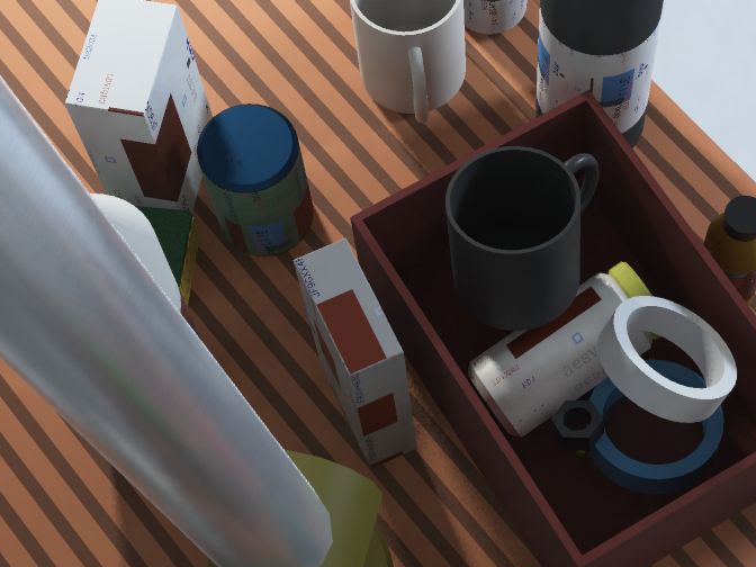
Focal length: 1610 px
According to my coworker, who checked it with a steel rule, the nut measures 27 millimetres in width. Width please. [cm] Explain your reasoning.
True size ≈ 2.7 cm, as given
There's nothing to calculate: the width is 2.7 cm.
